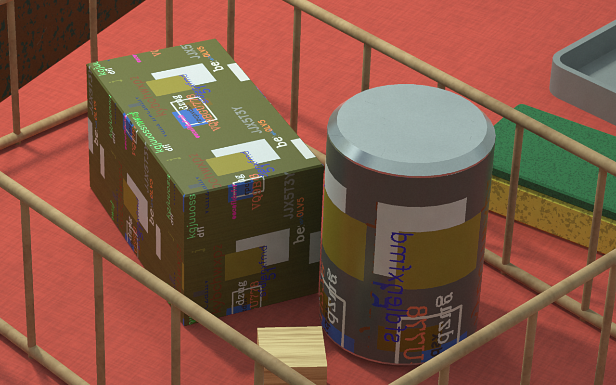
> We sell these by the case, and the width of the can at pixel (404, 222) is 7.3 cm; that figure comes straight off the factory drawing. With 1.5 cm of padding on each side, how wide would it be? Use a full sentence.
Going by the figure you gave, it's 10.3 cm.
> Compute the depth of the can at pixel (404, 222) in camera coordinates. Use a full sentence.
The camera sees the can at pixel (404, 222) at a depth of 90.5 cm.
